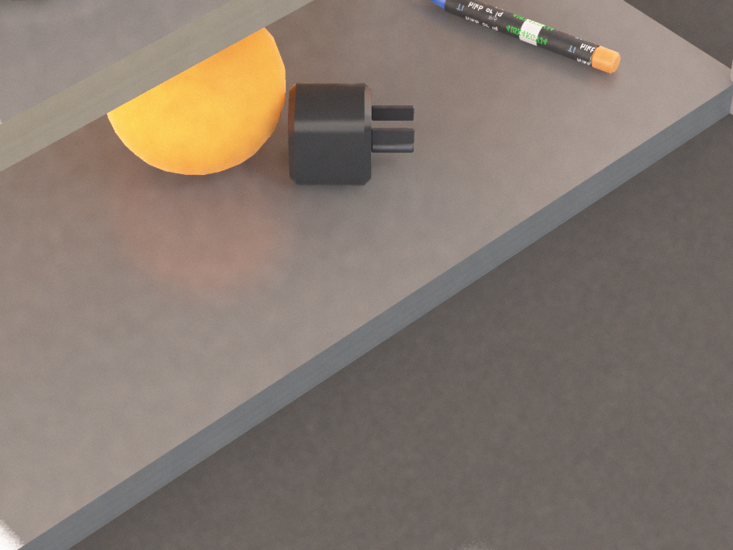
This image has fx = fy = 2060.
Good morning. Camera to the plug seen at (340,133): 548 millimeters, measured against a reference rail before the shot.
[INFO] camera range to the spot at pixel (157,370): 519 millimeters
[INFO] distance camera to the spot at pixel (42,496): 491 millimeters
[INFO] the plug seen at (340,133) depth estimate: 548 millimeters
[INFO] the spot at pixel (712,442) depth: 517 millimeters
